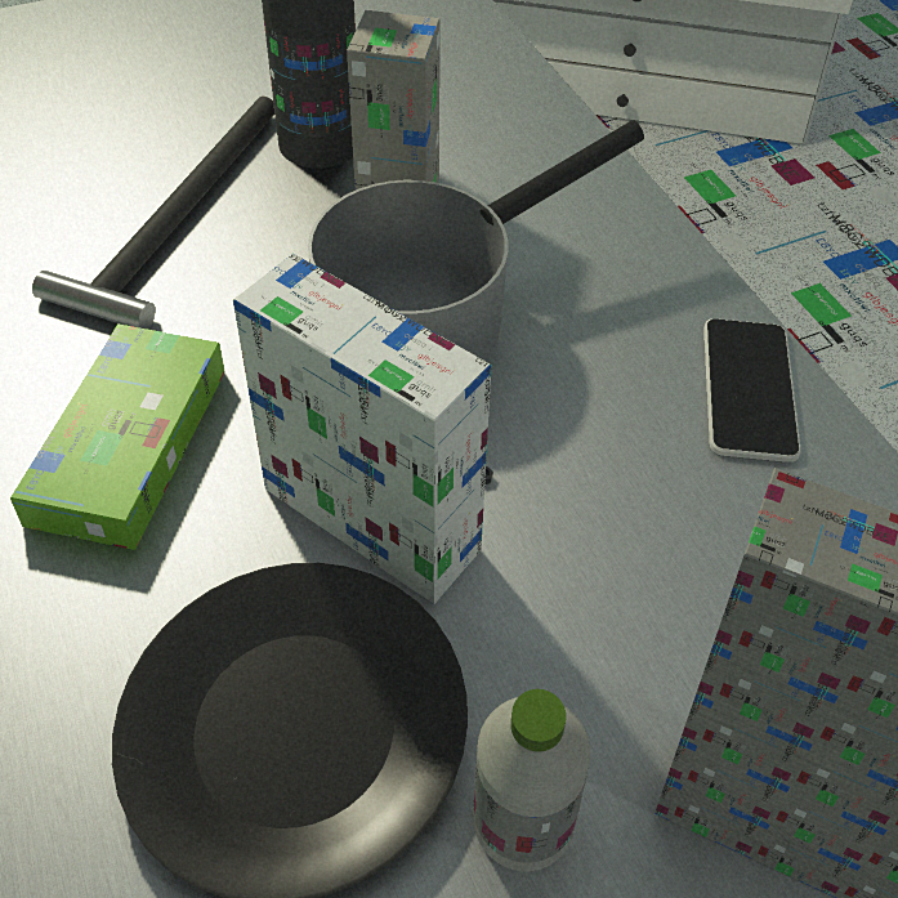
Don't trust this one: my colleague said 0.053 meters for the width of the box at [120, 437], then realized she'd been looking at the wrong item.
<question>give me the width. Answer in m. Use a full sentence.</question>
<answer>Width-wise, the box at [120, 437] comes in at 0.098 meters.</answer>
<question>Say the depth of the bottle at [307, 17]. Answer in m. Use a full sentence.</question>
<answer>Measured from the camera, the bottle at [307, 17] is 1.065 meters away.</answer>
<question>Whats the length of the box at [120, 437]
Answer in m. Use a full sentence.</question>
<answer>Along its longest axis, the box at [120, 437] measures 0.185 meters.</answer>
